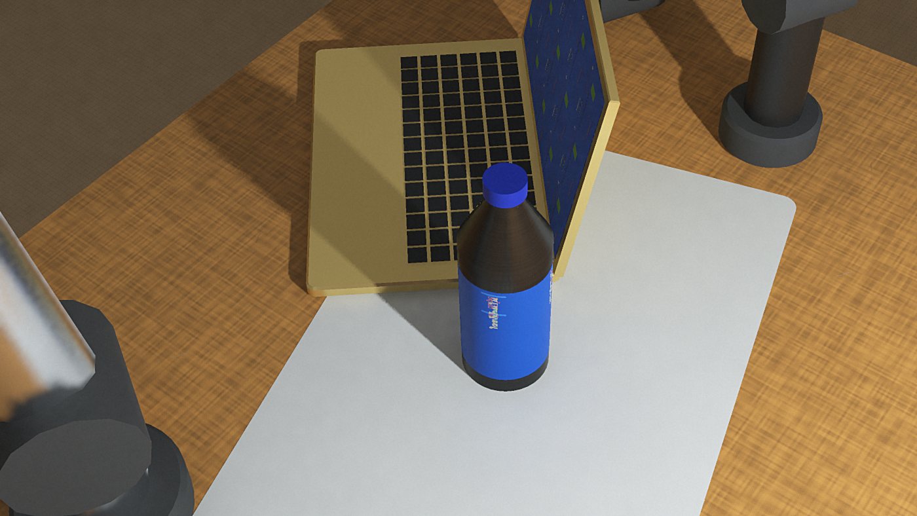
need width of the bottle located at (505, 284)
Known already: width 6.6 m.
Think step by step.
6.6 m can't be right, so I'll go by the picture.
Depth ~ 87.5 cm
Edges: (458, 276), (551, 276)
Apparent size = 551 - 458 = 93 px
Focal length ~ 1250 px
Physical size = depth * apparent size / focal length = 87.5 * 93 / 1250 = 6.5 cm
